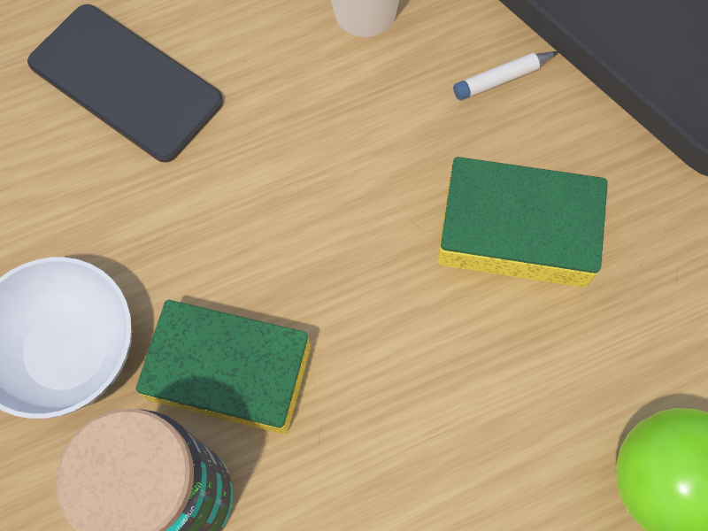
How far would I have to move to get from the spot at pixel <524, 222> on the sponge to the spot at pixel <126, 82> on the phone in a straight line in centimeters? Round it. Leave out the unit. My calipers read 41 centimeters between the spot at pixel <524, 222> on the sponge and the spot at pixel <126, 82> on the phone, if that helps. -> 41
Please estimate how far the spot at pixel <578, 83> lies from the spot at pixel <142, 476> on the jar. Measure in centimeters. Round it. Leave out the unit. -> 56
